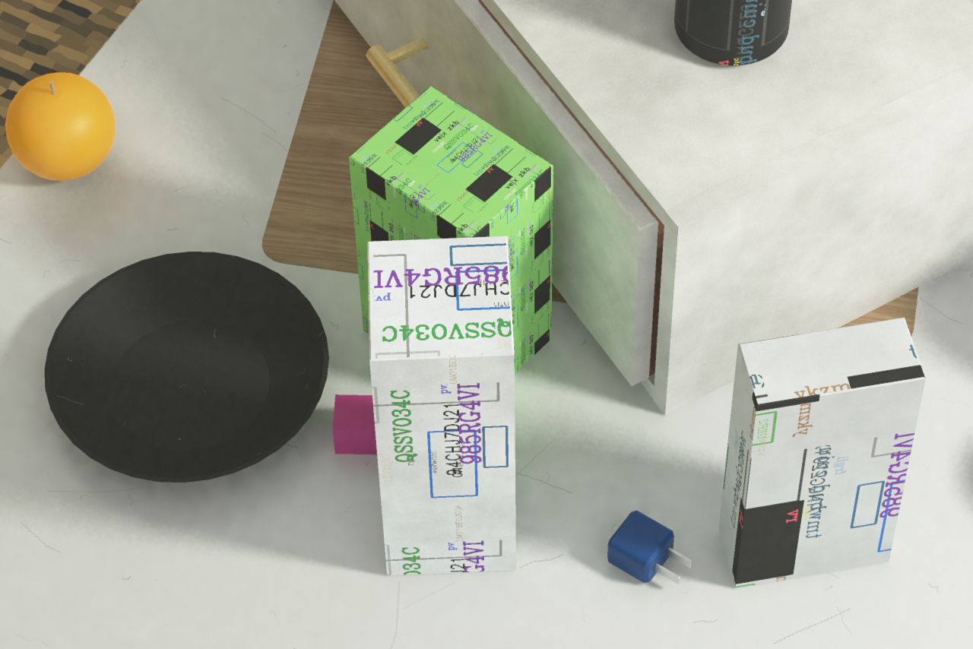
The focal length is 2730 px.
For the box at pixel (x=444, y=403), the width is 0.07 metres.
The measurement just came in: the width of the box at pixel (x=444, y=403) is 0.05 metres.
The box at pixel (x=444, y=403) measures 0.05 metres across.
